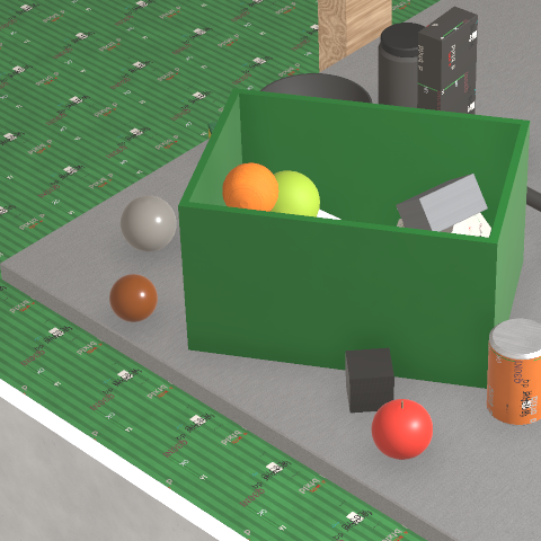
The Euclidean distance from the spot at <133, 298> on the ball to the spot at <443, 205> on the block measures 40 cm.
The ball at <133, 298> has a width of 6 cm.
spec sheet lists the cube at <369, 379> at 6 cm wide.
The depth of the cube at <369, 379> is 269 cm.
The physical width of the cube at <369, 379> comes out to 6 cm.
